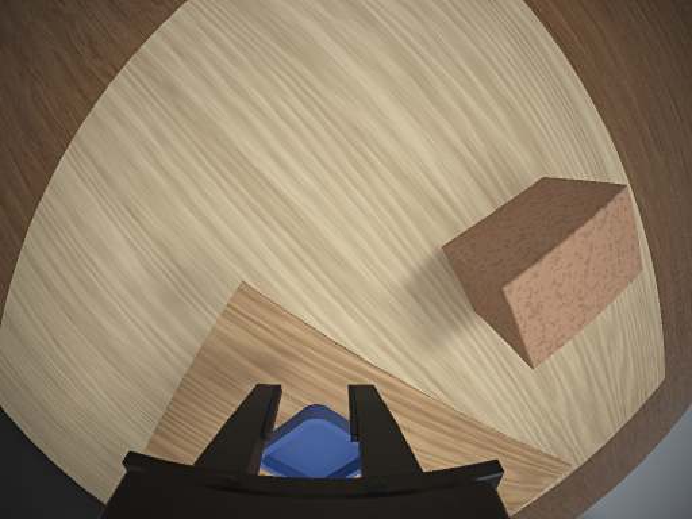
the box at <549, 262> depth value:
13 cm
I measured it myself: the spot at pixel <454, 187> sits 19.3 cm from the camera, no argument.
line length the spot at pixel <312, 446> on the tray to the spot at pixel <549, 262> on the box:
23.3 cm
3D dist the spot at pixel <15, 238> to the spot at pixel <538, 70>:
199.5 cm
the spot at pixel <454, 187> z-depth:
19.3 cm
